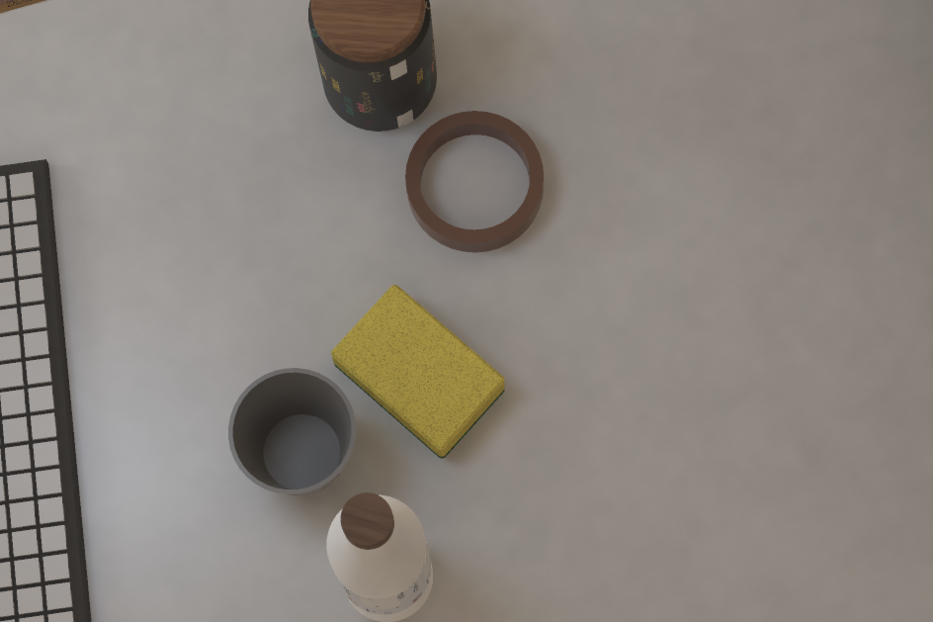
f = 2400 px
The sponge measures 0.07 m across.
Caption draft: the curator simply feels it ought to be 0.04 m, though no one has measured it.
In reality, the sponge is 0.07 m wide.
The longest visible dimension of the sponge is 0.1 m.
